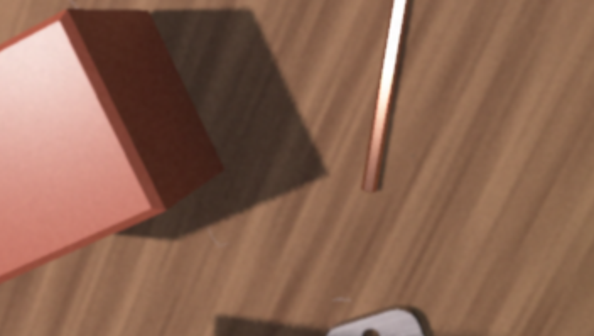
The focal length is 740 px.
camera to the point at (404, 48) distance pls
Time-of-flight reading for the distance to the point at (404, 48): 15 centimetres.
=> It's 15 centimetres.
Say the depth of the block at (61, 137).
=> The camera is 12.8 centimetres from the block at (61, 137).
